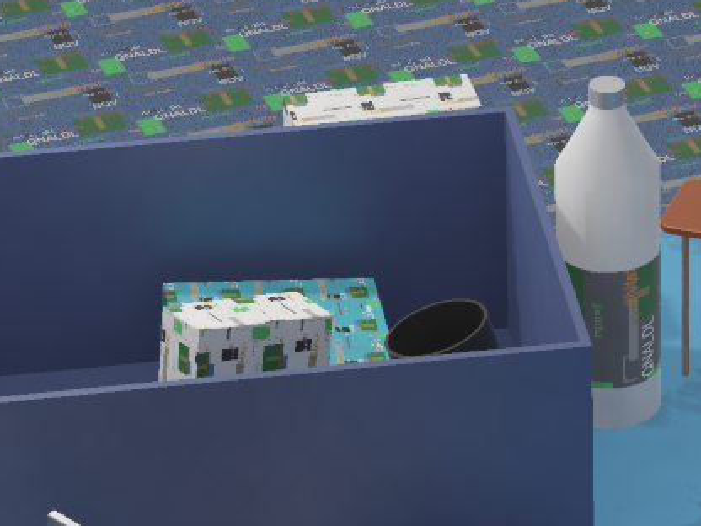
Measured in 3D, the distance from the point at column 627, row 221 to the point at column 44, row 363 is 55 centimetres.
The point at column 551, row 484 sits 499 centimetres from the camera.
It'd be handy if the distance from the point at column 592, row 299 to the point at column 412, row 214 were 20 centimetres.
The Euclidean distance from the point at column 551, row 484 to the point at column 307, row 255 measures 42 centimetres.
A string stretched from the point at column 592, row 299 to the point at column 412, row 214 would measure 21 centimetres.
